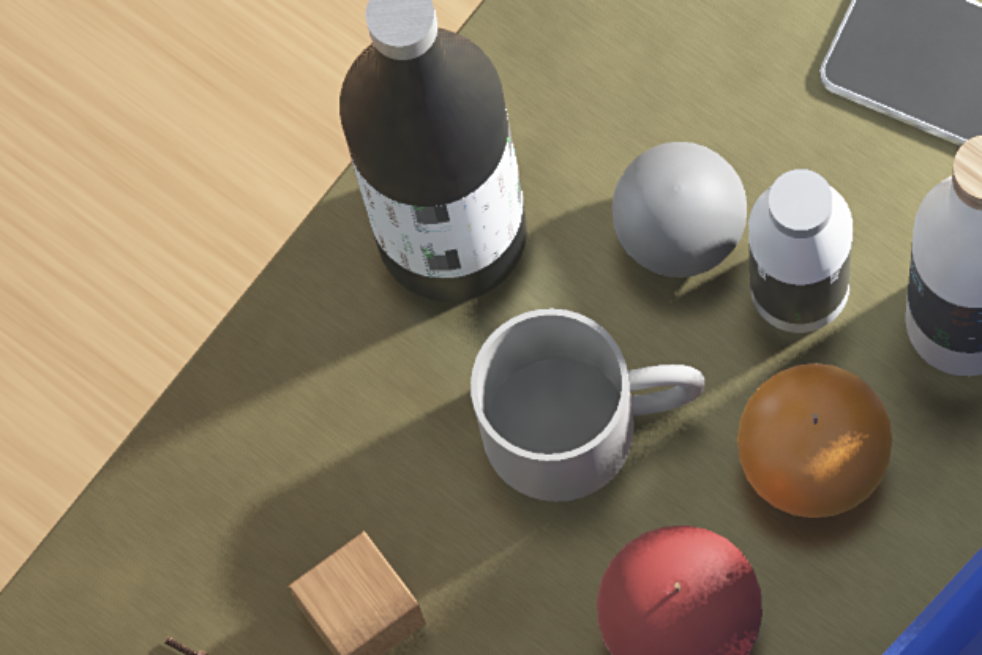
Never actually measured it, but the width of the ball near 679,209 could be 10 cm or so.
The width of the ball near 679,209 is 6 cm.
